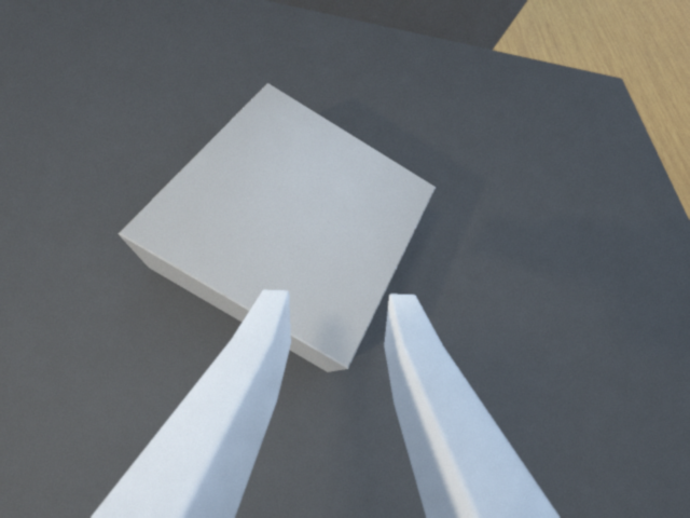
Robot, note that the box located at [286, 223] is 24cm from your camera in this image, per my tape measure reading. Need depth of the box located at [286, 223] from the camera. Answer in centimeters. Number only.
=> 24
